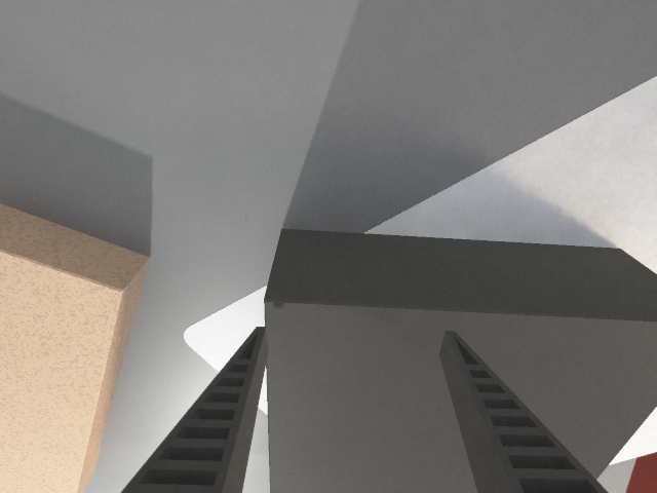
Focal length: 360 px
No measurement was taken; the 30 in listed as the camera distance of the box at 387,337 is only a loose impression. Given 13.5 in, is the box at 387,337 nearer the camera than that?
yes
